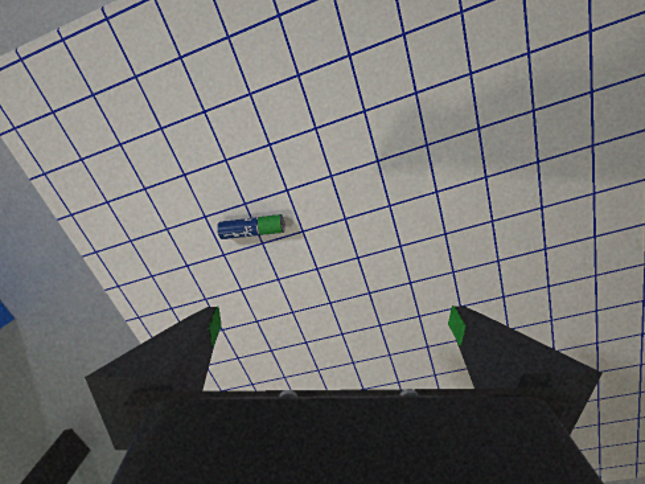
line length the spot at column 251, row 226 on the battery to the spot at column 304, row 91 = 10.2 centimetres.
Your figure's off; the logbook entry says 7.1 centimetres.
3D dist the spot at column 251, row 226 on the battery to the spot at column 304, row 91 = 7.1 centimetres.
